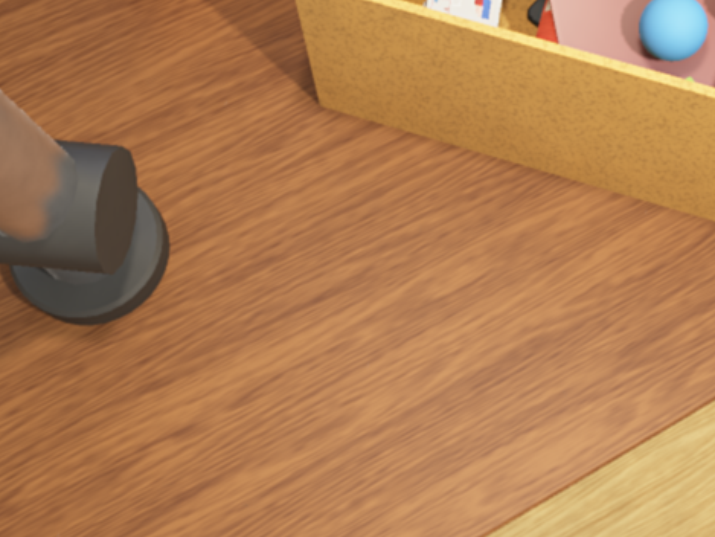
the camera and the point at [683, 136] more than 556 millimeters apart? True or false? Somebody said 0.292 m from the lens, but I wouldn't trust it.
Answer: true
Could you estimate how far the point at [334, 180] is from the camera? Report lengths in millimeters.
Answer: 1003 millimeters
